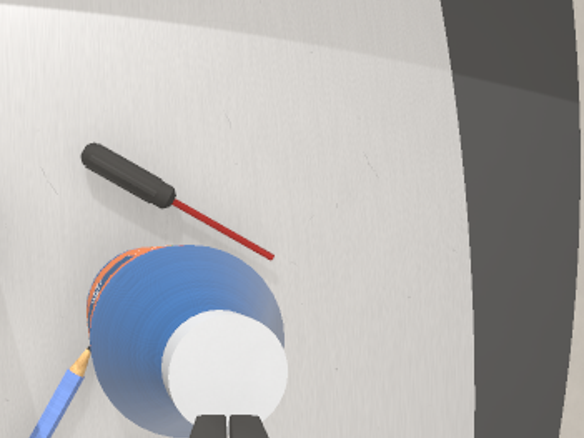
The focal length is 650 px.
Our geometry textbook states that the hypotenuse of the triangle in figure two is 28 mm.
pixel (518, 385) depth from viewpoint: 406 mm
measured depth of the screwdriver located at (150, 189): 322 mm
